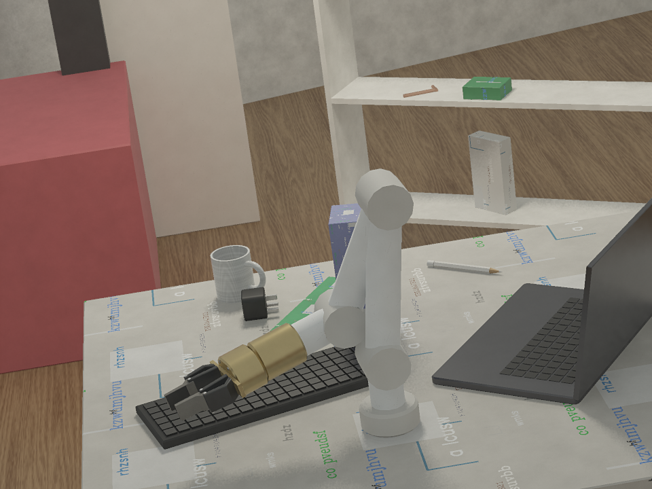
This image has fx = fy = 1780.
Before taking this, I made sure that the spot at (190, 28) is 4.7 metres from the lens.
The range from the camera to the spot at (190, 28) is 4.7 metres.
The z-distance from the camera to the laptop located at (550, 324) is 2.6 metres.
